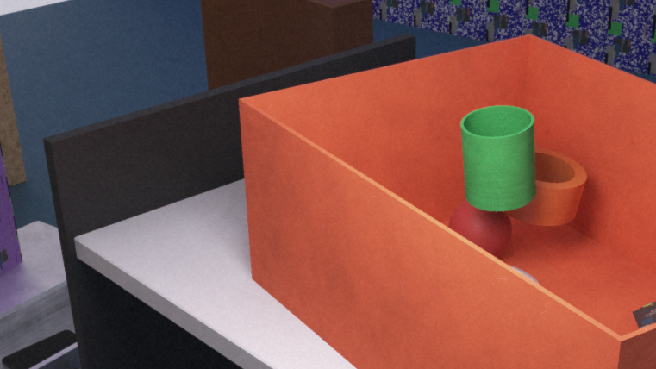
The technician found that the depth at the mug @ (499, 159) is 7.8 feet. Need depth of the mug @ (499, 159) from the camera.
7.8 feet
